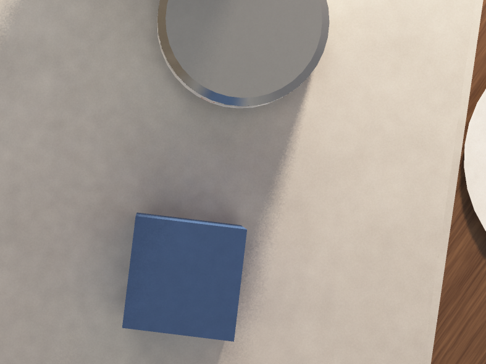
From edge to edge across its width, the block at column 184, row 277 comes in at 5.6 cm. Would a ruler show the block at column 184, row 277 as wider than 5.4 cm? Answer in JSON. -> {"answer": true}
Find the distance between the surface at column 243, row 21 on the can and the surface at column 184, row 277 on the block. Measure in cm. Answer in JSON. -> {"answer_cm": 13.5}
